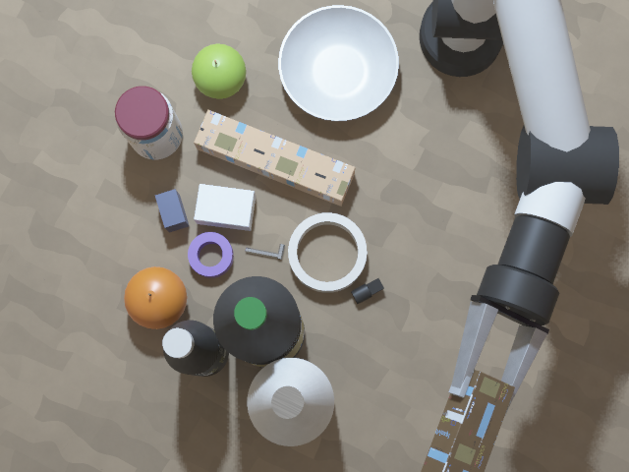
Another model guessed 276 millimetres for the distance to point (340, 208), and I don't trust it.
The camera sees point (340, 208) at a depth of 1280 millimetres.
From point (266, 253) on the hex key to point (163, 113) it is 218 millimetres.
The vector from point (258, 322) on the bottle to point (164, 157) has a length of 408 millimetres.
